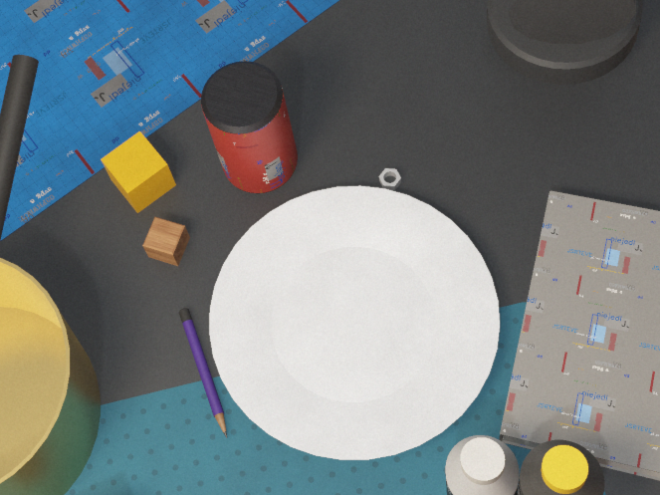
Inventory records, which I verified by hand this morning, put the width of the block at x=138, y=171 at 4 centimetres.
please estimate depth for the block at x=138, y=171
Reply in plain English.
110 centimetres.
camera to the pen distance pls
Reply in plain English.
That's 105 centimetres.
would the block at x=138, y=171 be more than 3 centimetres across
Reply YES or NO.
YES.
